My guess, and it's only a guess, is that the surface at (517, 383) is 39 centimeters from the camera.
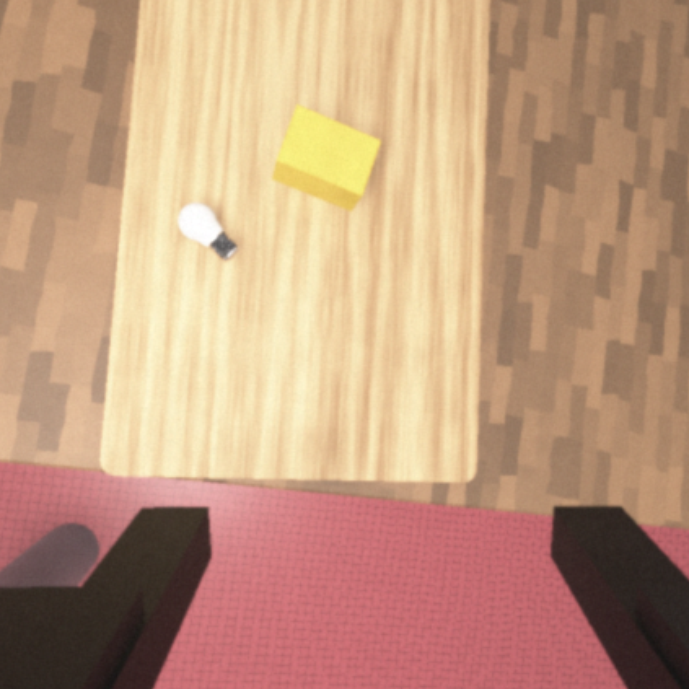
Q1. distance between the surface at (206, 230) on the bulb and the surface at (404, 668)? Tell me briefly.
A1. About 98.4 centimeters, straight-line.

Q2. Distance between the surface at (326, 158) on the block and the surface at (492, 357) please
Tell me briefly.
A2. Around 17.4 centimeters.

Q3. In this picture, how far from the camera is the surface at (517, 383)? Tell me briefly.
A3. Approximately 40.8 centimeters.

